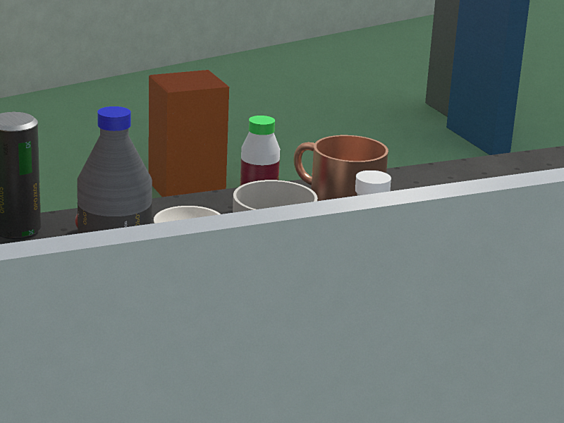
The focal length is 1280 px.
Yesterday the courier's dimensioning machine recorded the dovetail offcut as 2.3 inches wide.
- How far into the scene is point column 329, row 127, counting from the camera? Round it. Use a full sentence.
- Point column 329, row 127 sits 180 inches from the camera.
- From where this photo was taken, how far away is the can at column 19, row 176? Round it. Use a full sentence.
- The depth of the can at column 19, row 176 is 54 inches.
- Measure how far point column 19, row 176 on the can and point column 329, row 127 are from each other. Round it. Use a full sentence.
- Taking depth into account, point column 19, row 176 on the can and point column 329, row 127 are 127 inches apart.
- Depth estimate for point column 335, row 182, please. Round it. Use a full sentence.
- The depth at point column 335, row 182 is 59 inches.
